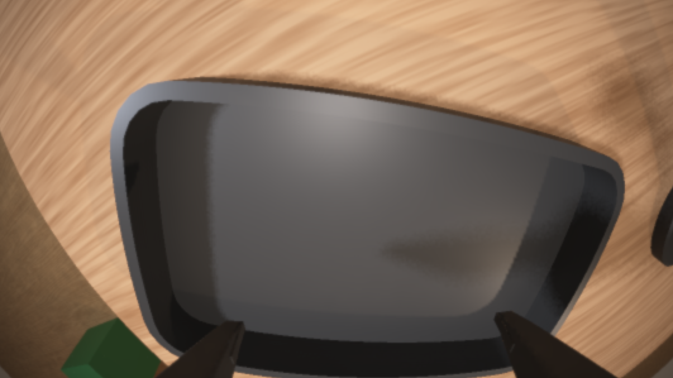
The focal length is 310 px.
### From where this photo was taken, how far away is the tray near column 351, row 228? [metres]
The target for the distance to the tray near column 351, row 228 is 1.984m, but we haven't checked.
0.155m

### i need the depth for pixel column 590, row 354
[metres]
0.231m

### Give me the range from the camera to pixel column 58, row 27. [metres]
0.111m

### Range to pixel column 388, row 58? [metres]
0.129m

